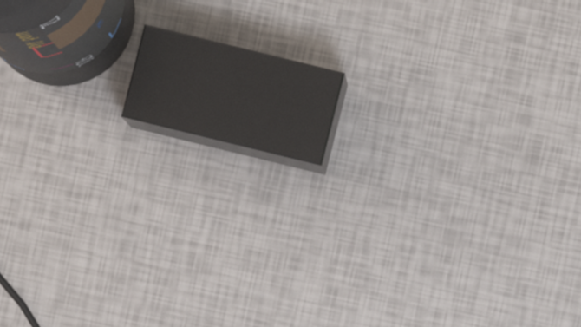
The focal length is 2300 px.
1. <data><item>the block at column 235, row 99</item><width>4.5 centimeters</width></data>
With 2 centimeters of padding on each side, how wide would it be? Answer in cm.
8.5
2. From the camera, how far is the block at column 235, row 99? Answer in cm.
99.7
